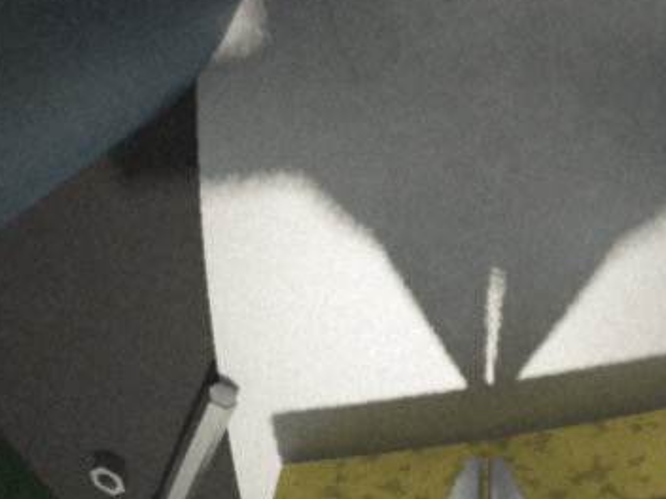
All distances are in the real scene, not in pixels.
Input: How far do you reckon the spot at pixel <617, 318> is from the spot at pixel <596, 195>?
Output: 27 millimeters
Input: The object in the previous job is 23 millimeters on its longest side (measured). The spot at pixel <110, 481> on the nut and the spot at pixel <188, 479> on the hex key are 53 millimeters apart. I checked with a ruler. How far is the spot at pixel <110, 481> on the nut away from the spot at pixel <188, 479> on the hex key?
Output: 53 millimeters
